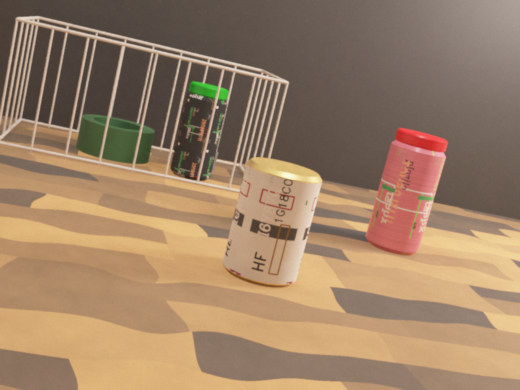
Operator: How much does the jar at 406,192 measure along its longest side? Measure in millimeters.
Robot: 156
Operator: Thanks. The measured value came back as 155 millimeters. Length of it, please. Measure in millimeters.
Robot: 155
